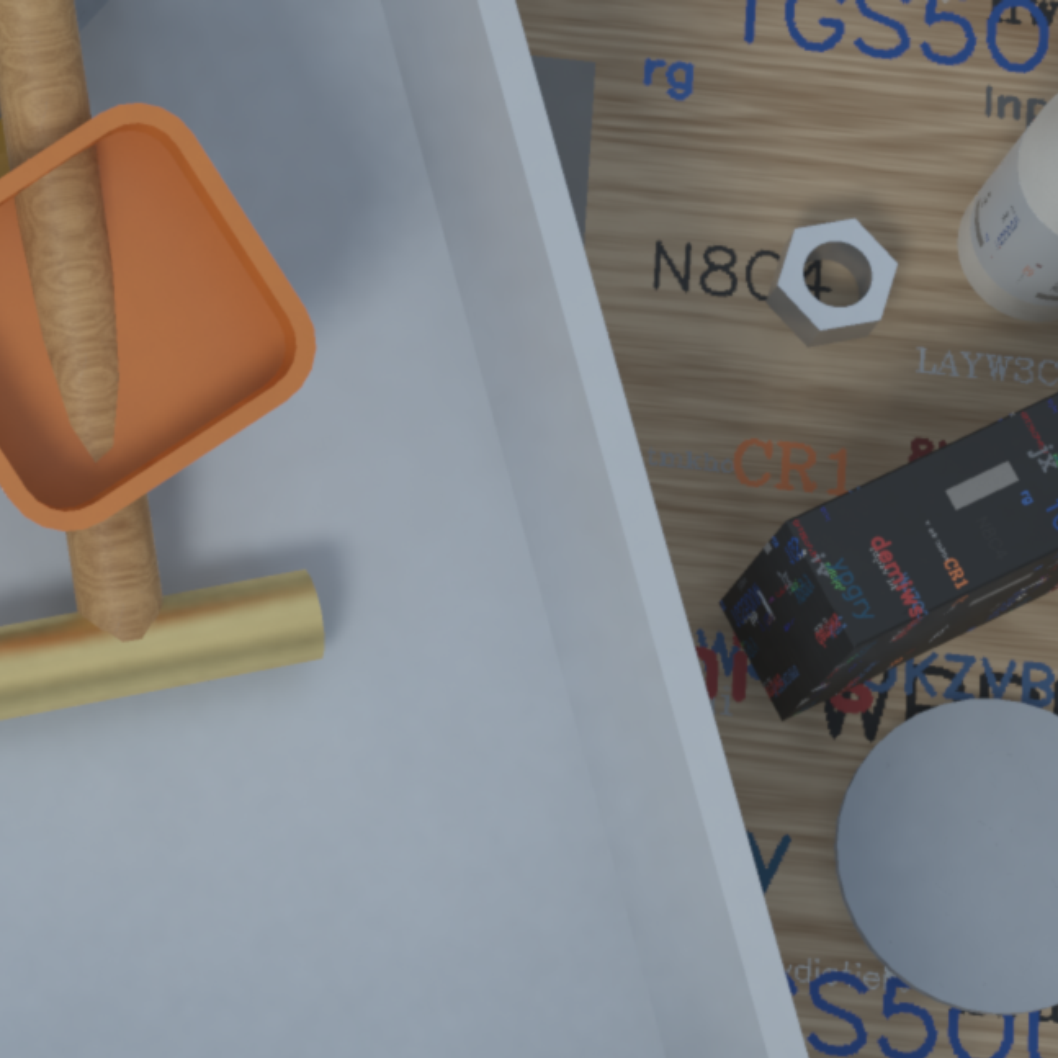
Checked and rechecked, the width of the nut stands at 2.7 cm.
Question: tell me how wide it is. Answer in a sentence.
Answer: The answer is 2.7 cm.

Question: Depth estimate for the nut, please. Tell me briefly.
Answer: Depth: 100.9 cm.

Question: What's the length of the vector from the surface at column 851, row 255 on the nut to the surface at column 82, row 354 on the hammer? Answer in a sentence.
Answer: It comes to 19.9 cm.

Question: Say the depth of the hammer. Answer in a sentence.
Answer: The camera is 94.3 cm from the hammer.

